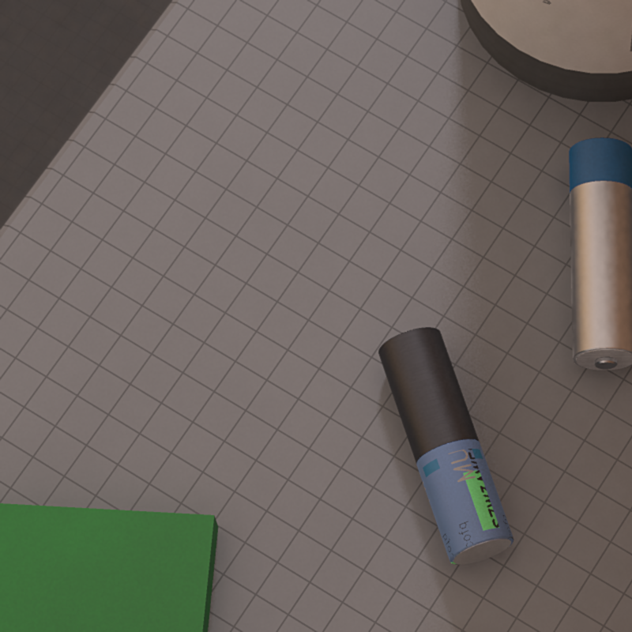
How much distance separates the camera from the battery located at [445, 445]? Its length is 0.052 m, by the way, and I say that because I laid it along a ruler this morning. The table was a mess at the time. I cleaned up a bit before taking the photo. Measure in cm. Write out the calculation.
Physical size = 5.2 cm (from the question)
Edge pixels: (406, 331), (484, 559)
Size in the image = √((484 − 406)² + (559 − 331)²) = 241 px
Focal length ≈ 2600 px
Distance = focal length × physical size ÷ size in the image = 2600 × 5.2 ÷ 241 = 56.1 cm
